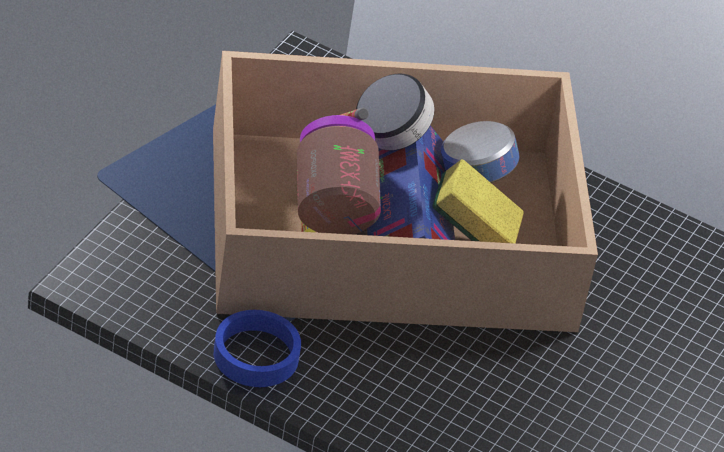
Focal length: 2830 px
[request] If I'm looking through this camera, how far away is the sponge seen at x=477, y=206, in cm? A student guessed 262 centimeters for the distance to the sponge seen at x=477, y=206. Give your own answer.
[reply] roughly 311 centimeters
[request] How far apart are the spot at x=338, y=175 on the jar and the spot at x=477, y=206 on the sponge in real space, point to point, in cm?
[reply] roughly 17 centimeters
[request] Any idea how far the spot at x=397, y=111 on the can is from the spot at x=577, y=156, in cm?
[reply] roughly 21 centimeters
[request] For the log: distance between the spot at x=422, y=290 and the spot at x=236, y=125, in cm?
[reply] roughly 35 centimeters
